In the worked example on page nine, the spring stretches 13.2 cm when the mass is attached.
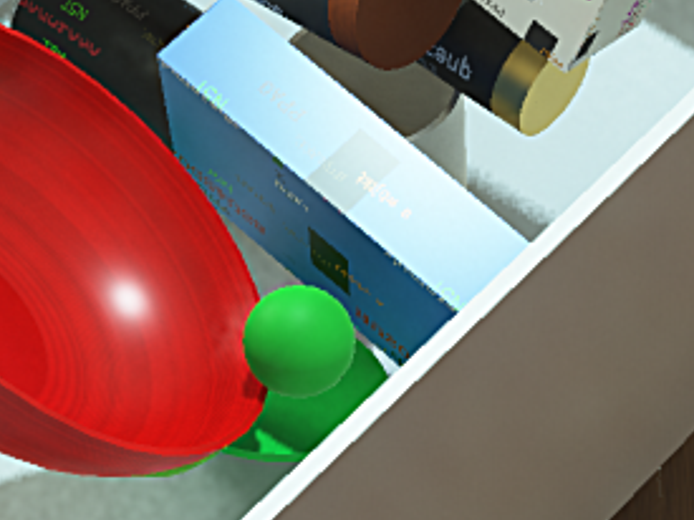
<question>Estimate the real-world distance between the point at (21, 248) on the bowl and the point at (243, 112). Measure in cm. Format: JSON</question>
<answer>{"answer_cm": 9.7}</answer>
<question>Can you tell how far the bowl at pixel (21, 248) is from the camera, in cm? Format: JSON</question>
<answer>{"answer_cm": 104.3}</answer>
